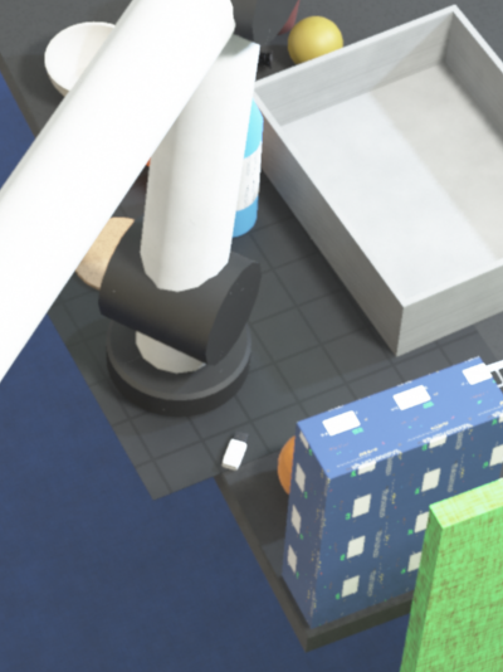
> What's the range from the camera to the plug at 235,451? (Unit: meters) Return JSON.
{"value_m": 2.28}
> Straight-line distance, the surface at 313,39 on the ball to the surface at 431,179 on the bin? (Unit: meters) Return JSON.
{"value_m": 0.19}
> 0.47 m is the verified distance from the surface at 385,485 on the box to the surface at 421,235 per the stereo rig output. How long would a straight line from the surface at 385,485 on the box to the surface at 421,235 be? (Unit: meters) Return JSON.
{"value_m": 0.47}
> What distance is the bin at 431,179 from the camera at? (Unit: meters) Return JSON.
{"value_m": 2.49}
